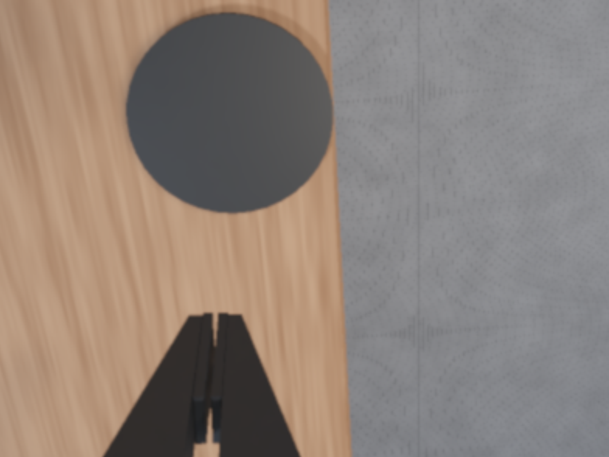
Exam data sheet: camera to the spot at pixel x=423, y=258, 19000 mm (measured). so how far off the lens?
Roughly 1049 mm. The 19000 mm figure must have the wrong number or unit.
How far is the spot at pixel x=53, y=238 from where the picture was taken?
307 mm
